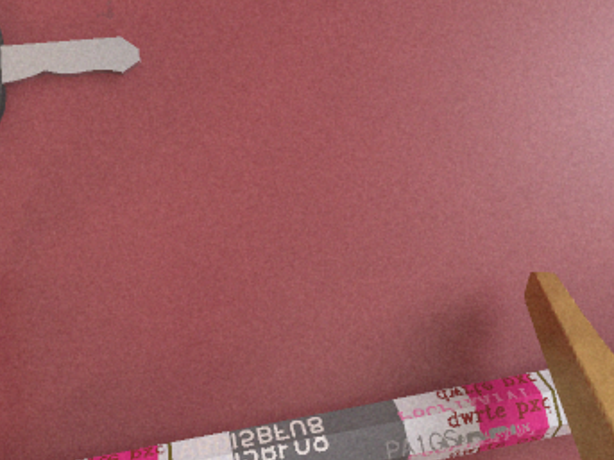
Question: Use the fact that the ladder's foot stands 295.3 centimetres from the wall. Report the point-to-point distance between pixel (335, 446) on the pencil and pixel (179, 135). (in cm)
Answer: About 5.7 centimetres.

